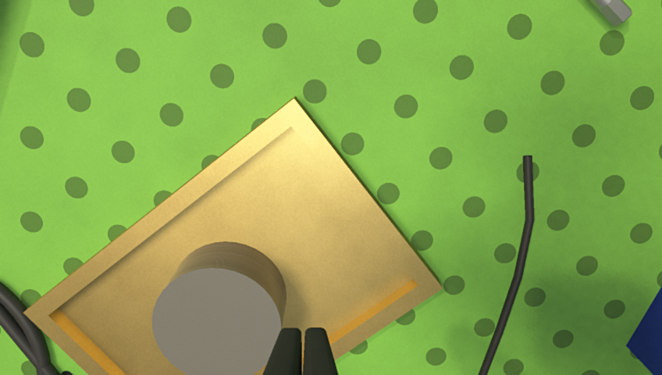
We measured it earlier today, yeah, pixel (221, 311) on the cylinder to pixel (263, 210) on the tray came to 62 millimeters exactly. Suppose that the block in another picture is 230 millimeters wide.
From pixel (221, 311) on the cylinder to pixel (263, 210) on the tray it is 62 millimeters.
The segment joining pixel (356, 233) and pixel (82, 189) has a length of 164 millimeters.
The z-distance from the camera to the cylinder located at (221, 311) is 287 millimeters.
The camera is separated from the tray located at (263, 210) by 310 millimeters.
